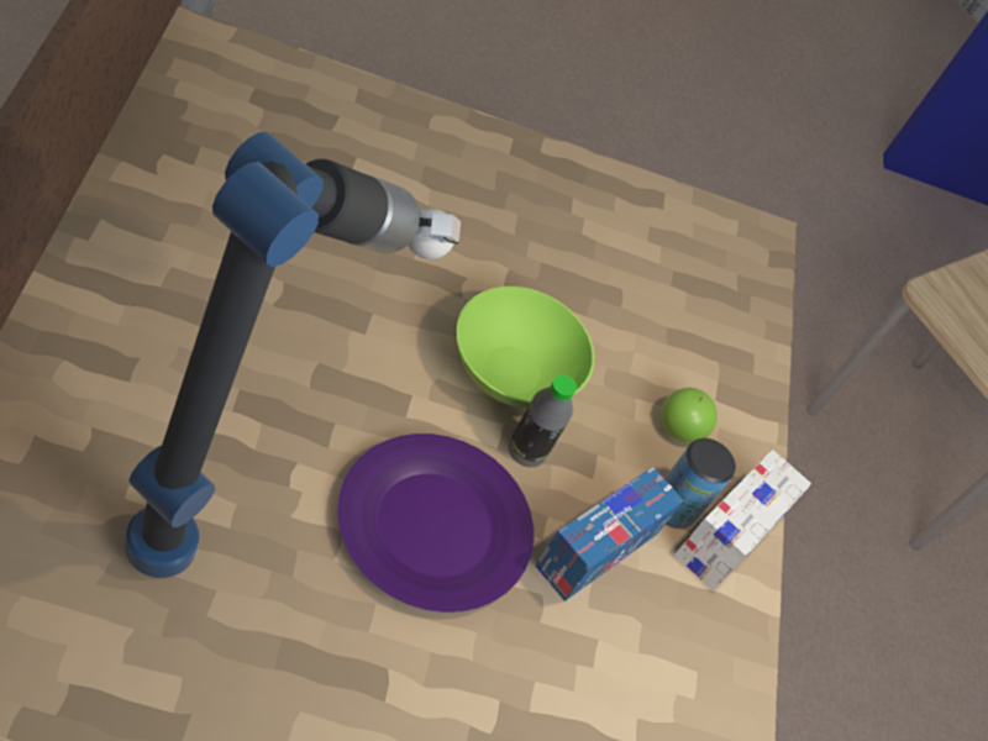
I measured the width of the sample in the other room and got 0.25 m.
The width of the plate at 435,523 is 0.24 m.
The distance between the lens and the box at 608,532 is 1.56 m.
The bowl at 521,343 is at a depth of 1.8 m.
